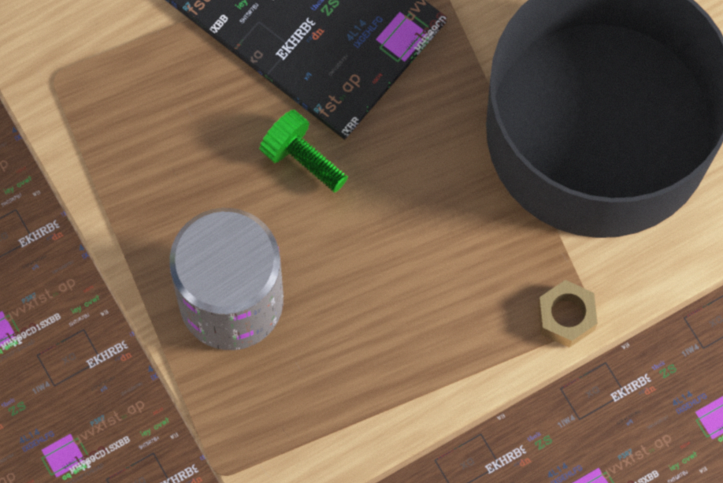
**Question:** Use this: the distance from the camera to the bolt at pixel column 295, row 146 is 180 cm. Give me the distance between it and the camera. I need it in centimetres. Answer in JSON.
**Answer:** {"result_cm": 180}

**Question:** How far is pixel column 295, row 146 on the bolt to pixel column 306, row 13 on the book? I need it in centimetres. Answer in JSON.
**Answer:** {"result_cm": 11}

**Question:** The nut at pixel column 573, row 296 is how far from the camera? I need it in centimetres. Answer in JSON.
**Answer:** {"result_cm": 178}

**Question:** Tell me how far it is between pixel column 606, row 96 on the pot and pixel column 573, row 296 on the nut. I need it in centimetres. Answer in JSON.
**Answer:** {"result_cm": 16}

